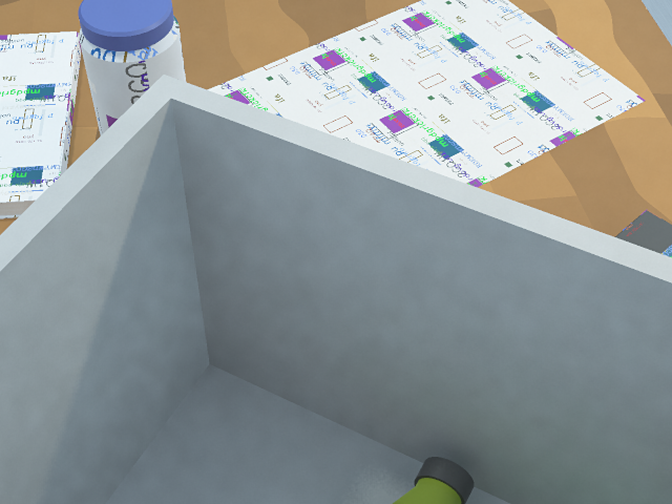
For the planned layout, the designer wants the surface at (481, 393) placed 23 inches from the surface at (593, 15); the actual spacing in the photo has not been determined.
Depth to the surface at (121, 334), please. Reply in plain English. The depth is 20.4 inches.
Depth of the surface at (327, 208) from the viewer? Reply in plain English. It's about 18.8 inches away.
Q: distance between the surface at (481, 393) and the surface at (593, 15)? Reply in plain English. About 19.4 inches.
